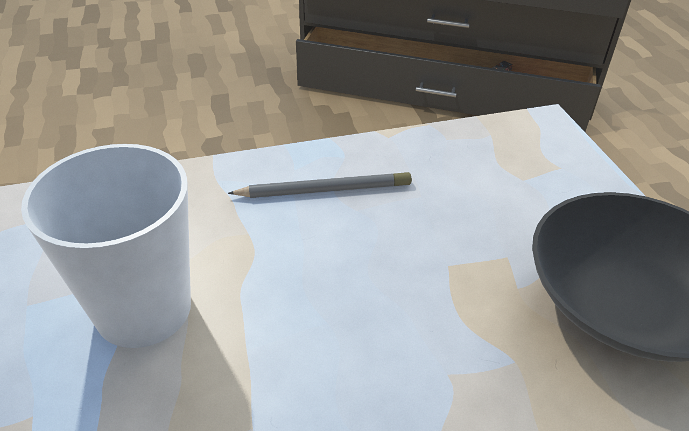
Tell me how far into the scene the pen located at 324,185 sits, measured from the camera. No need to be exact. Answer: approx. 48 cm
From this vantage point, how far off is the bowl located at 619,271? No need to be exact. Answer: approx. 42 cm
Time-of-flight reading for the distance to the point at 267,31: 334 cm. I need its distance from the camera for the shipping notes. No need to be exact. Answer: 334 cm
